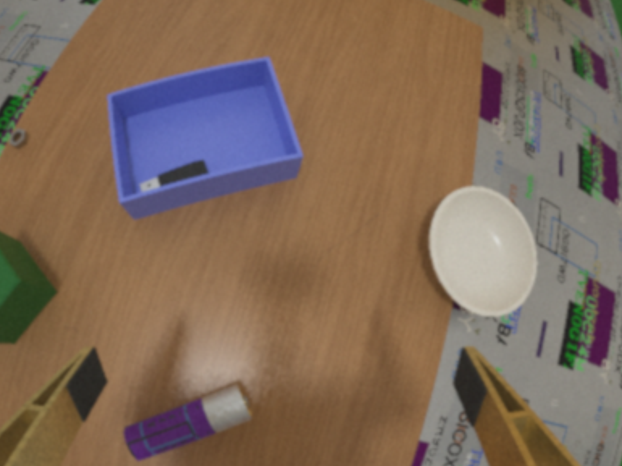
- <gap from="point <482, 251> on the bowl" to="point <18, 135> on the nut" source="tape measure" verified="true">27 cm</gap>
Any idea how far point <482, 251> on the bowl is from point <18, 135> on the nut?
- 27 cm
